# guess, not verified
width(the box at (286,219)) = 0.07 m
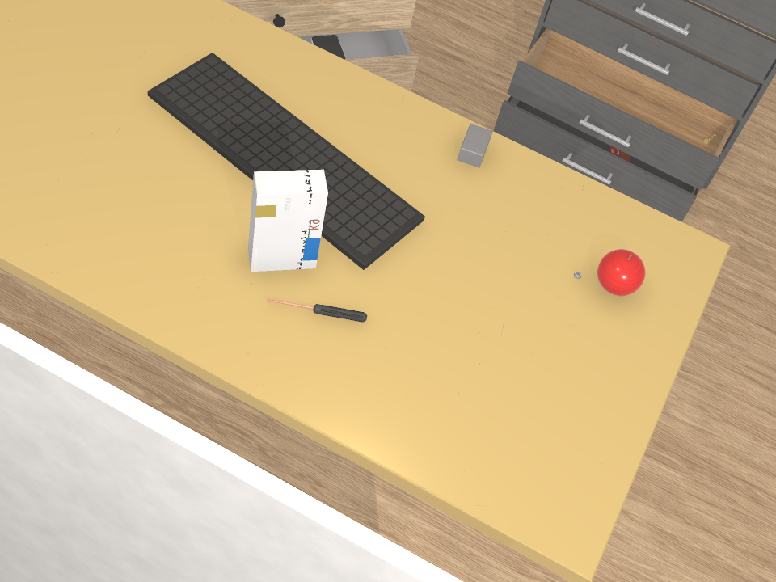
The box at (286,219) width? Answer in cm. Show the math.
Depth ≈ 134.2 cm
Endpoints: (250, 220), (322, 220)
Span in the image = 322 − 250 = 72 px
Focal length ≈ 1060 px
Real span = depth × span in the image / focal length = 134.2 × 72 / 1060 = 9.1 cm
